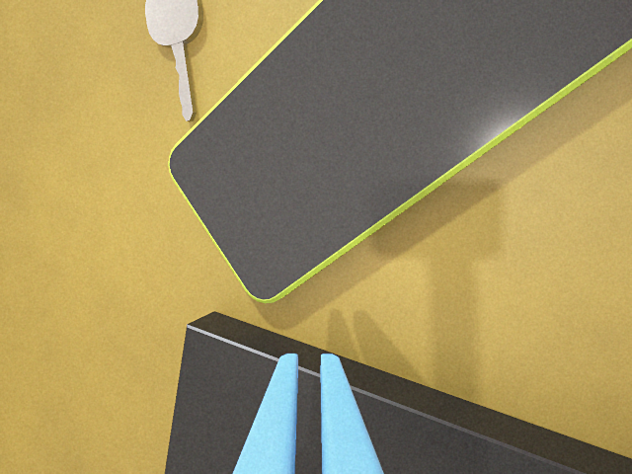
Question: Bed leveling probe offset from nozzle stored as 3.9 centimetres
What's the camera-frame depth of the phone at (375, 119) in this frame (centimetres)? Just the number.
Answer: 14.5

